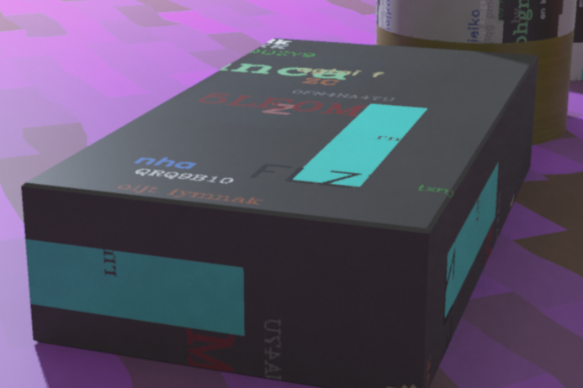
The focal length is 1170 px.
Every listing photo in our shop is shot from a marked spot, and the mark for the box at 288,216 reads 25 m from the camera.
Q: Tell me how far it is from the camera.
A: Roughly 24.9 cm. The 25 m figure must have the wrong number or unit.
